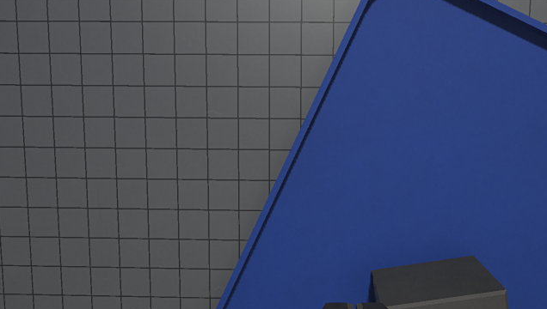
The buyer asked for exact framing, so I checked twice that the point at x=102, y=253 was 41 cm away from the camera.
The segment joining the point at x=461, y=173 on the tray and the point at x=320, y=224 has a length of 10.8 cm.
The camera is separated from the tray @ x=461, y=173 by 37.4 cm.
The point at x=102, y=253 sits 41 cm from the camera.
